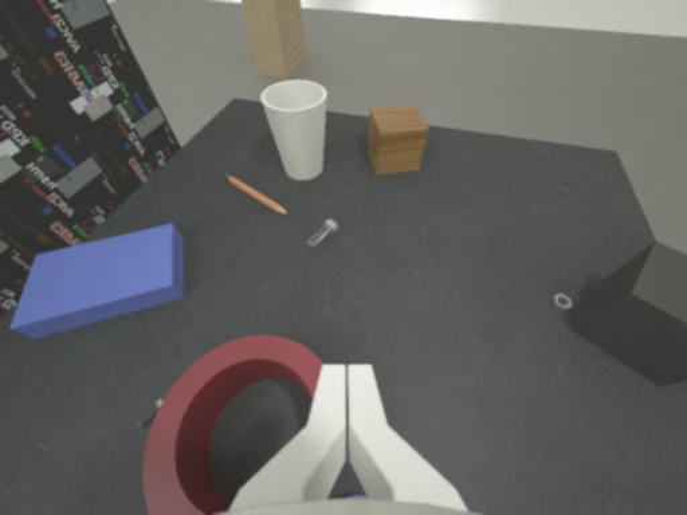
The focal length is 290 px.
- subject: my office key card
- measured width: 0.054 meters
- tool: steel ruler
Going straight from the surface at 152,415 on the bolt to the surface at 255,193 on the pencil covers 0.227 meters.
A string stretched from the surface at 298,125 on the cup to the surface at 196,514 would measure 0.301 meters.
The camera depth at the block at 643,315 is 0.194 meters.
